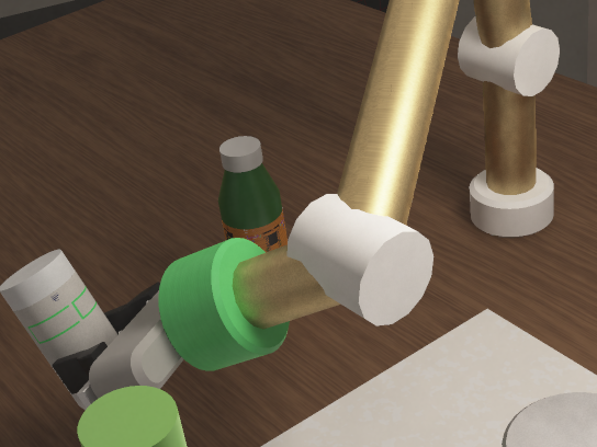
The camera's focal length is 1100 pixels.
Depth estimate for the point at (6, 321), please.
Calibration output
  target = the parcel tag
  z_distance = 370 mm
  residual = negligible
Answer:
891 mm.
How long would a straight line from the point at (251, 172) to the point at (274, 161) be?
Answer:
263 mm.
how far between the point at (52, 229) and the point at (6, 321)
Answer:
134 mm.
